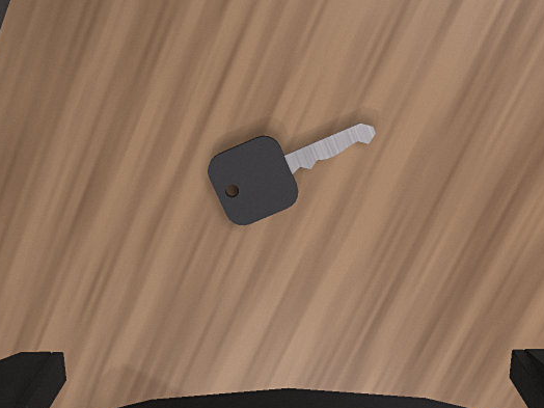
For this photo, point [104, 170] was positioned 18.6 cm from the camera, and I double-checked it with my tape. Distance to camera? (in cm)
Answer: 18.6 cm.
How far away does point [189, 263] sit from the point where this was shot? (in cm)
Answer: 19.3 cm.
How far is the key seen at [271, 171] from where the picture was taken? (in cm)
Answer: 18.4 cm.
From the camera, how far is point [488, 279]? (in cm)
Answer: 19.5 cm.
